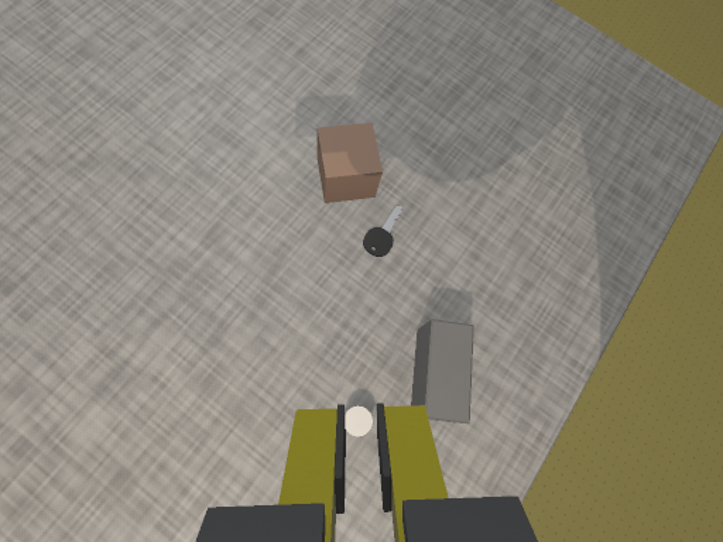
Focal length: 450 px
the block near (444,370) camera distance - 31 cm
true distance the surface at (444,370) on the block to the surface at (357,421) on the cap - 7 cm
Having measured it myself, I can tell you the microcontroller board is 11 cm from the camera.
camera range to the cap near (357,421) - 32 cm
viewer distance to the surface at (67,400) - 33 cm
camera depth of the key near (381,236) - 39 cm
